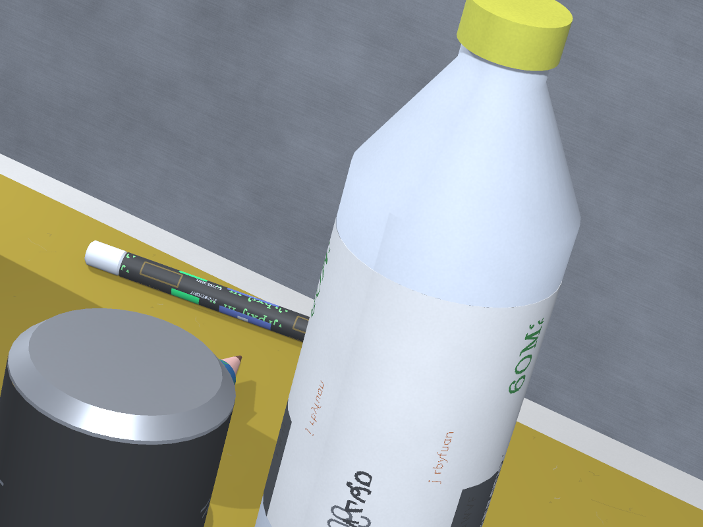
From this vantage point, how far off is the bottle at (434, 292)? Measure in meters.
0.578

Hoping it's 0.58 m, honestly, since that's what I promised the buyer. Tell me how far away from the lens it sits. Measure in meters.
0.578

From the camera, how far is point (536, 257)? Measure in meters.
0.579

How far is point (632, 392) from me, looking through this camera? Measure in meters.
1.139

